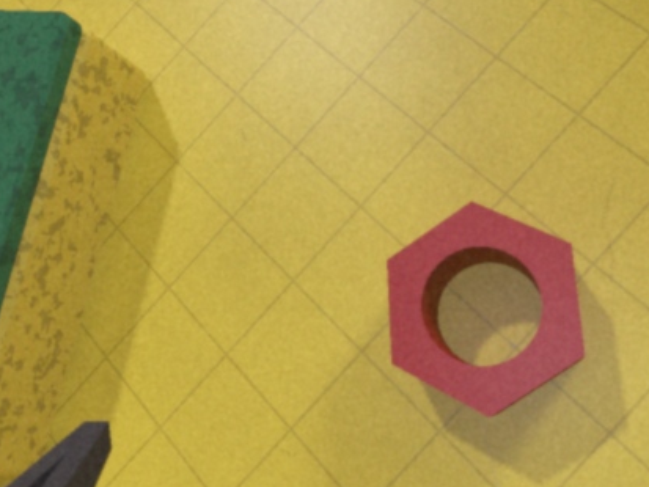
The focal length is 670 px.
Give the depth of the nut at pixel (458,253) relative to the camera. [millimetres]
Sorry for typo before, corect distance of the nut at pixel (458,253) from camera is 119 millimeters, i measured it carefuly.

119mm.

